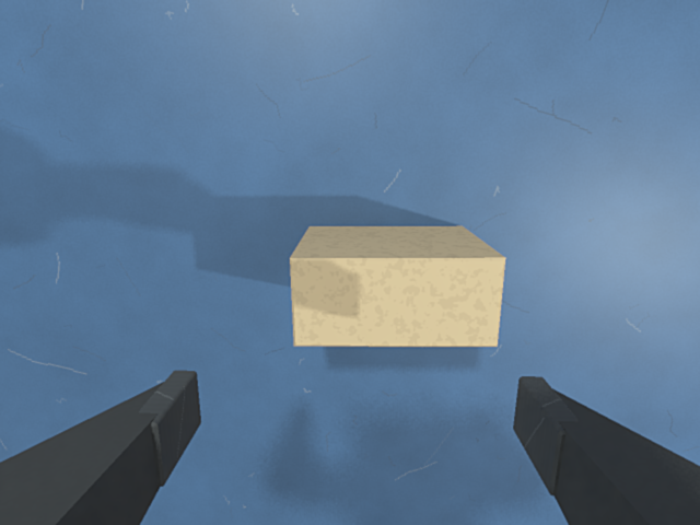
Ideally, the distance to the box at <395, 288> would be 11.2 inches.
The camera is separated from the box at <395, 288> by 5.4 inches.
